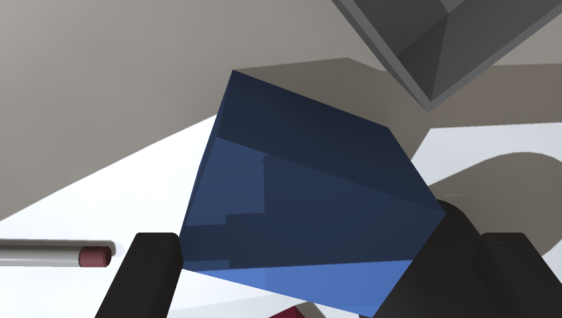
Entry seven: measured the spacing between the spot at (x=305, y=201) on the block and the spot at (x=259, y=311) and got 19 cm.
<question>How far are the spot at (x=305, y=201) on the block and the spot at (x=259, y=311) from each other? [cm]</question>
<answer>No need to estimate: it's 19 cm.</answer>
